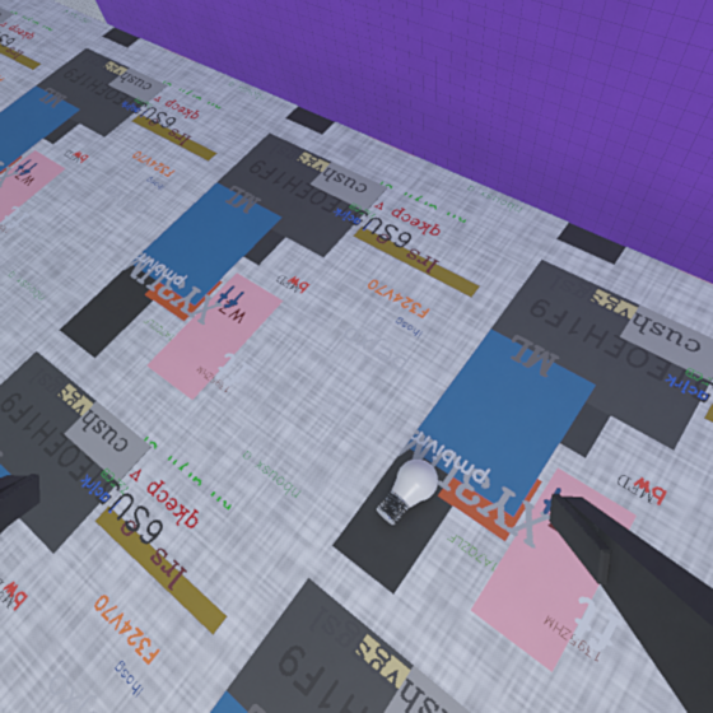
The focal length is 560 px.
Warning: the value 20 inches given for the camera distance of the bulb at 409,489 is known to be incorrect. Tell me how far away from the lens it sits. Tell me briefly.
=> The camera sees the bulb at 409,489 at a depth of 12.9 inches.
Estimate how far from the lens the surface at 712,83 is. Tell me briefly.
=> The surface at 712,83 has a depth from the camera of 21.6 inches.
